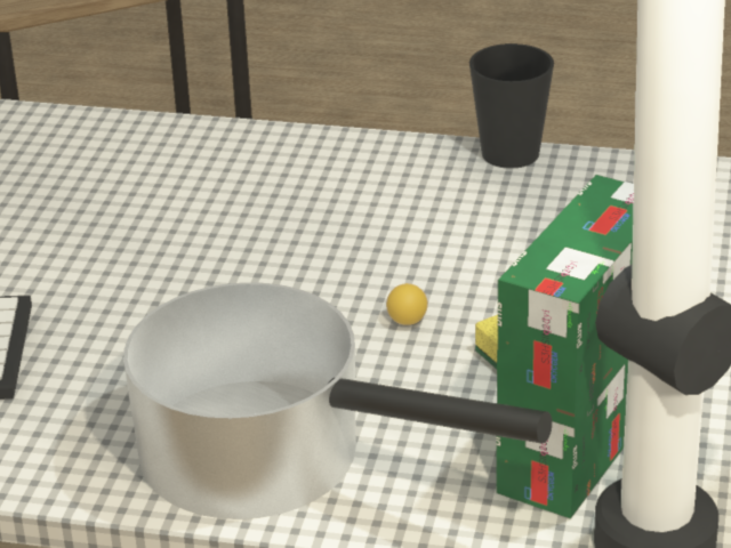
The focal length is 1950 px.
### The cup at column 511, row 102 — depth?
Looks like 6 ft.

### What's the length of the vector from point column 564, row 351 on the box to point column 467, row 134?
Roughly 7 ft in a straight line.

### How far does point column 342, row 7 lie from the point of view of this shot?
13 ft or so.

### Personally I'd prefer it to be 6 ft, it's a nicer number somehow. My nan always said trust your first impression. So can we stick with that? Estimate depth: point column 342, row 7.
About 13 ft.

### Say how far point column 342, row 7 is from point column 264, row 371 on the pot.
Around 8 ft, point to point.

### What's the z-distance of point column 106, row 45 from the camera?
Close to 13 ft.

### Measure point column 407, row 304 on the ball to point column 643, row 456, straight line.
Somewhere around 1 ft.

